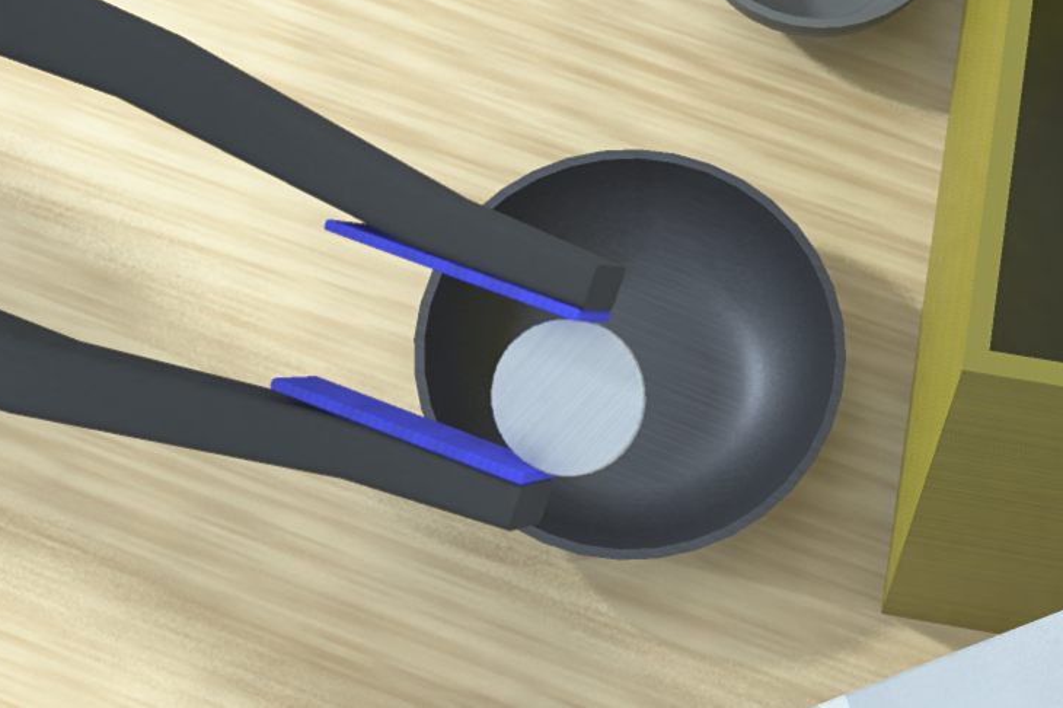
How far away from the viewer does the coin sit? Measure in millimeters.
approximately 411 millimeters

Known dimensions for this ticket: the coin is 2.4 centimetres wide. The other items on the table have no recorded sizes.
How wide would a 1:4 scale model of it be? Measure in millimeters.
6 millimeters

